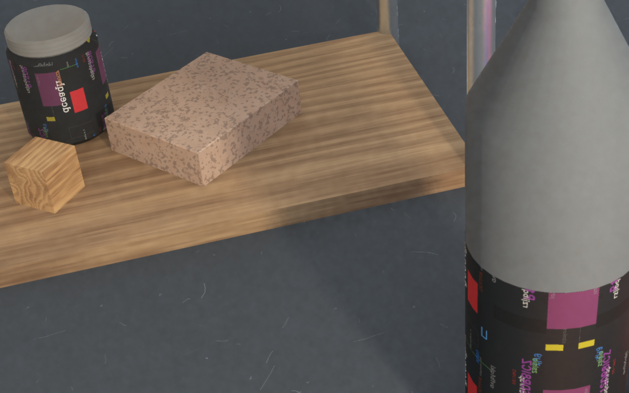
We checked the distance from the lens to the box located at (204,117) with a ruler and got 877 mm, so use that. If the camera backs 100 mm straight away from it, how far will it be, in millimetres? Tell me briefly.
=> Going by the figure you gave, it's 977 mm.
